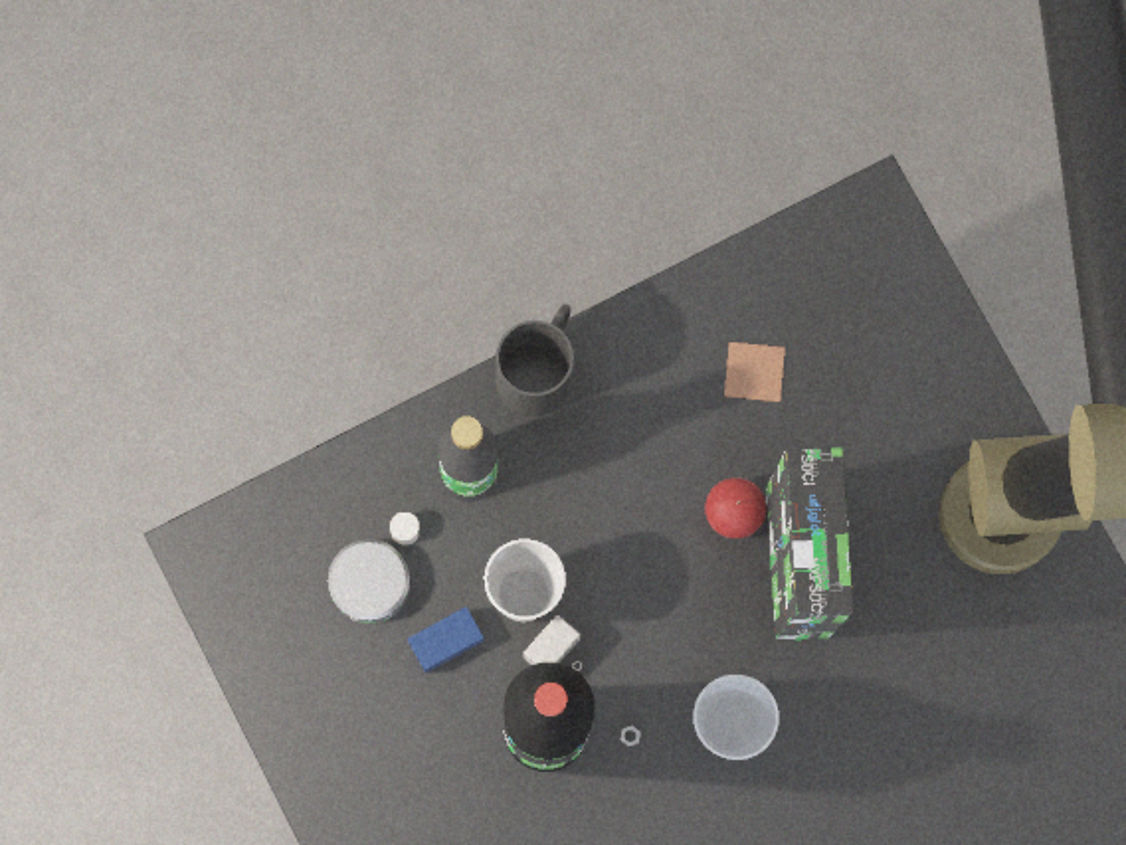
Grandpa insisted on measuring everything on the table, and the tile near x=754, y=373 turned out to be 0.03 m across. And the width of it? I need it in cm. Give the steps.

Real span ≈ 3.0 cm, as given
There's nothing to calculate: the width is 3.0 cm.
